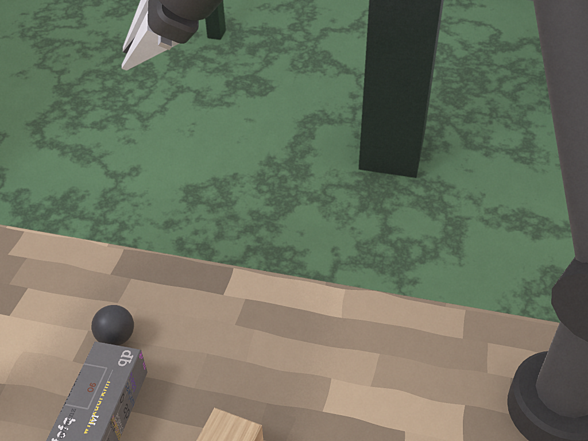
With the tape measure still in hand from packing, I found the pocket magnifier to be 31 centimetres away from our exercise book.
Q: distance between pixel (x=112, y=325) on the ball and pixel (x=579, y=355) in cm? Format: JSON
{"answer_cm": 40.6}
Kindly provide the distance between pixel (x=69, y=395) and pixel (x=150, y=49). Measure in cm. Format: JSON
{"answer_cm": 34}
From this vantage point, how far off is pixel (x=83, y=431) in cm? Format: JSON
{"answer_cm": 60.7}
